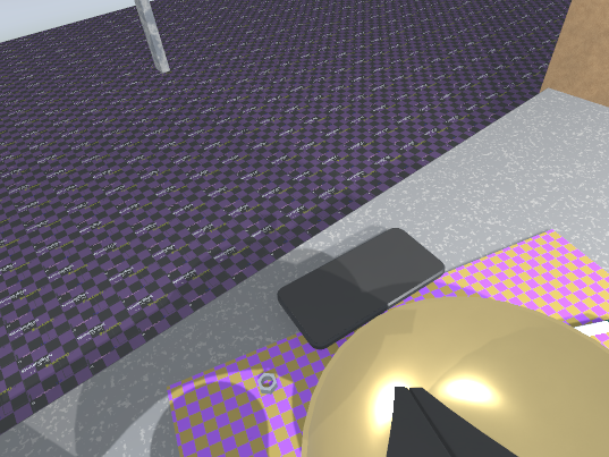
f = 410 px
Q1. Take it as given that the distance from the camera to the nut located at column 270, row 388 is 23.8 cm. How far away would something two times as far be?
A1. It works out to 47.6 cm.

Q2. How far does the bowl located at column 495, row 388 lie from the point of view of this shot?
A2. Depth: 22.2 cm.

